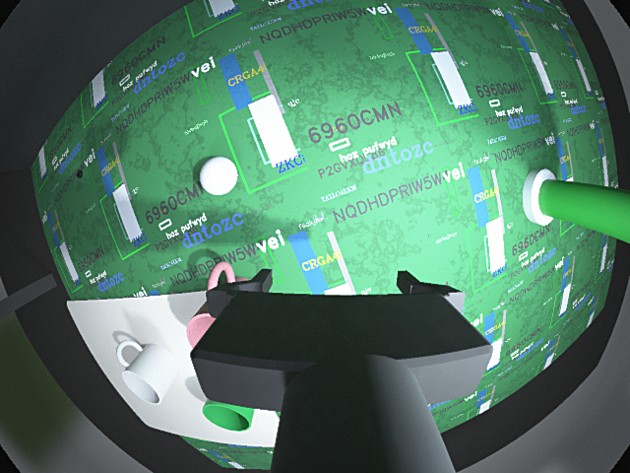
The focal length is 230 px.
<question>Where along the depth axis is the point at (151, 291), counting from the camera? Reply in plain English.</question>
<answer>29.7 centimeters, roughly.</answer>
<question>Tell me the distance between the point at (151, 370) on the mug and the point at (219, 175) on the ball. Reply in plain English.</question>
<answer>Roughly 32.4 centimeters.</answer>
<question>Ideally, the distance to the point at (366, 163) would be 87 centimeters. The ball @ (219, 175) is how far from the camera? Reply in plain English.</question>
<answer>It's about 21.9 centimeters away.</answer>
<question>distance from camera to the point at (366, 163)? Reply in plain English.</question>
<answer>The point at (366, 163) sits about 25.5 centimeters away.</answer>
